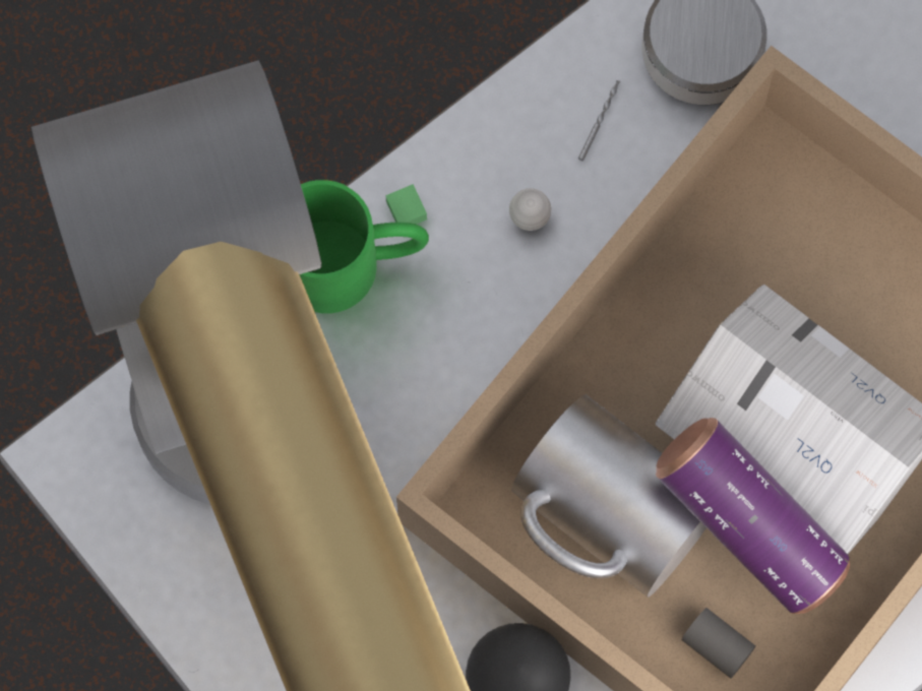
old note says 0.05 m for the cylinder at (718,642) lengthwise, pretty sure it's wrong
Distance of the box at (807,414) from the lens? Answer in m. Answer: 2.03
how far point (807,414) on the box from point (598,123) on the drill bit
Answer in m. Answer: 0.29
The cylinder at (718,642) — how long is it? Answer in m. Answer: 0.04
